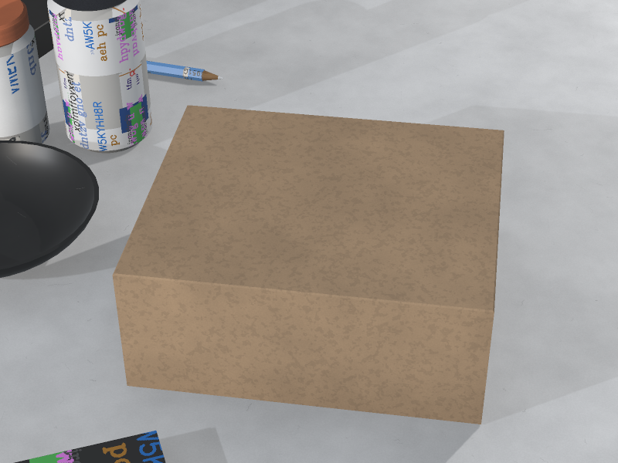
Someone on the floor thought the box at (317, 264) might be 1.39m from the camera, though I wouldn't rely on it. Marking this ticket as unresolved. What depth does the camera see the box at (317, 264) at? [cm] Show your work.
Actual size ≈ 19.7 cm
Edges: (128, 238), (495, 277)
Apparent size = √((495 − 128)² + (277 − 238)²) = 369 px
Focal length ≈ 1230 px
Depth = focal length × actual size / apparent size = 1230 × 19.7 / 369 = 65.7 cm
